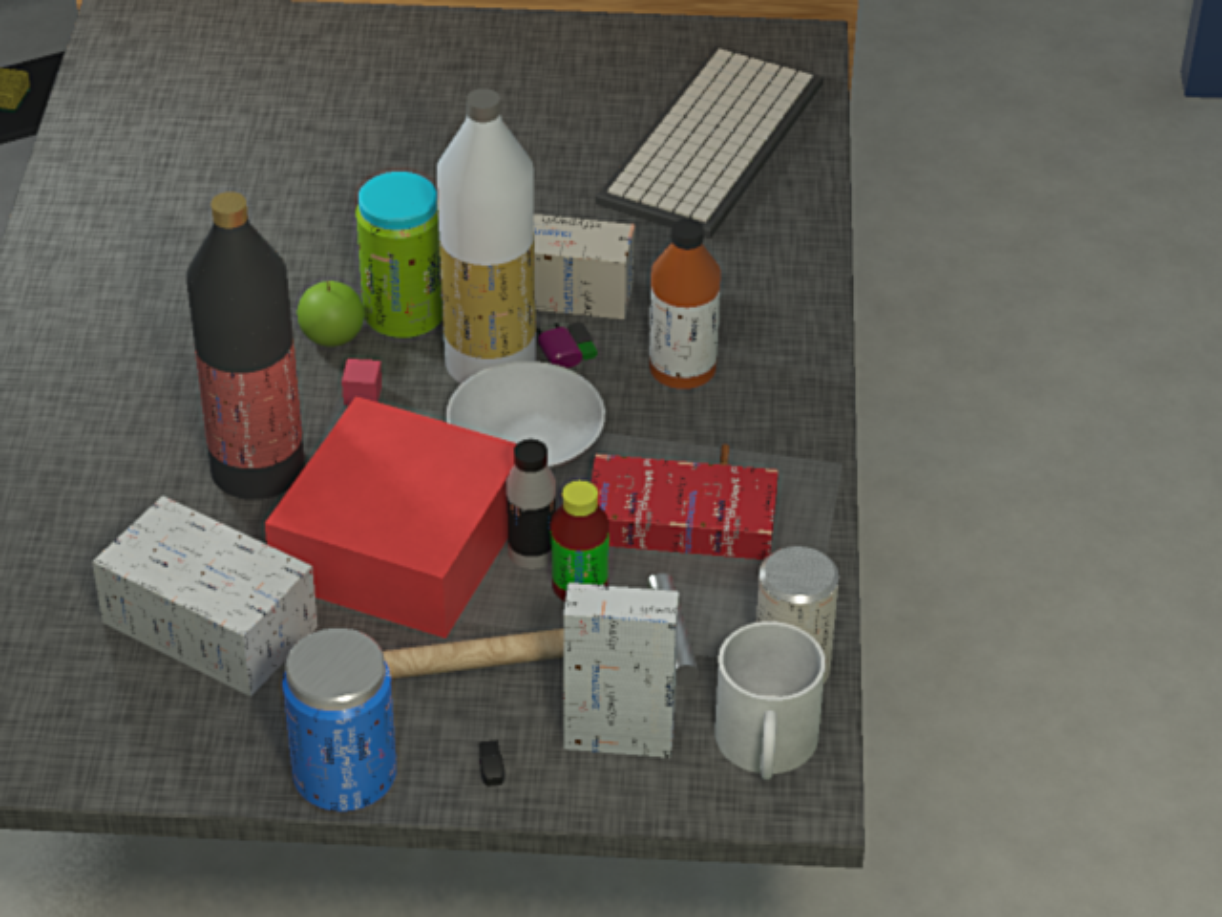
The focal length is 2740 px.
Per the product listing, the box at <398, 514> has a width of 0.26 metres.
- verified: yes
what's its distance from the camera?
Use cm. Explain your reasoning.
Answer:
Actual size ≈ 26.0 cm (as stated)
Endpoints: (294, 482), (500, 546)
Size in pixels = √((500 − 294)² + (546 − 482)²) = 216 px
Depth = focal length × actual size ÷ size in pixels = 2740 × 26.0 ÷ 216 = 329.8 cm
